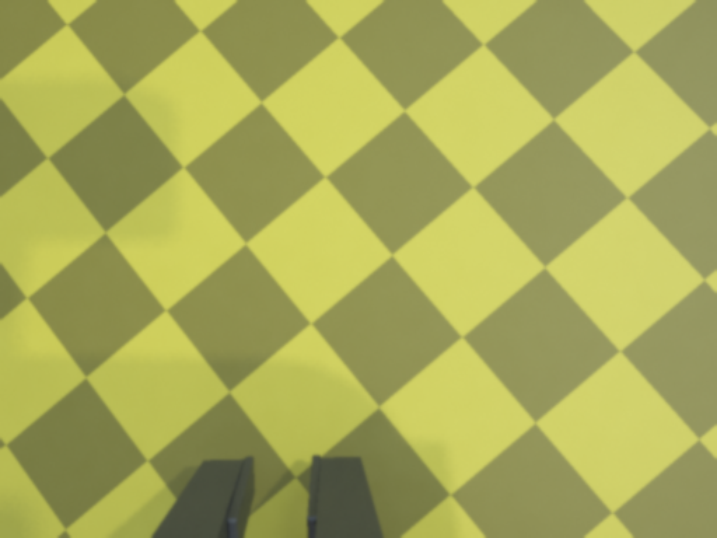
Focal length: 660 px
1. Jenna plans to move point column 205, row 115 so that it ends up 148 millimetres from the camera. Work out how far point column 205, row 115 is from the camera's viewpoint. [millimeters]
125 millimetres
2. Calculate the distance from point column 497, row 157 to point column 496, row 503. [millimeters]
60 millimetres
